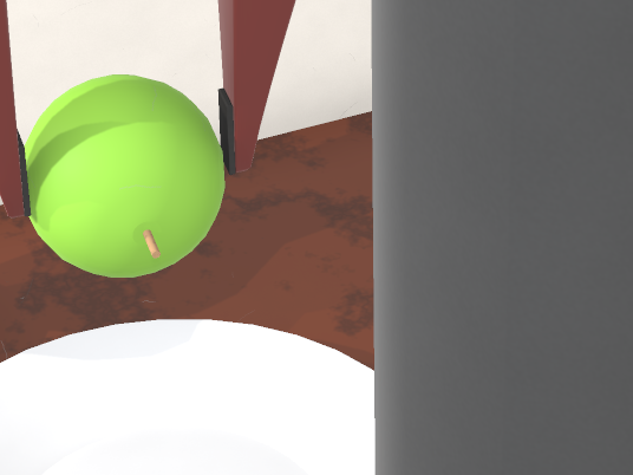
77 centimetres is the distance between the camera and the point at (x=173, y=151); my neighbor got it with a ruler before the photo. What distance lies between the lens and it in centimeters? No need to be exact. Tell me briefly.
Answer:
77 centimetres.
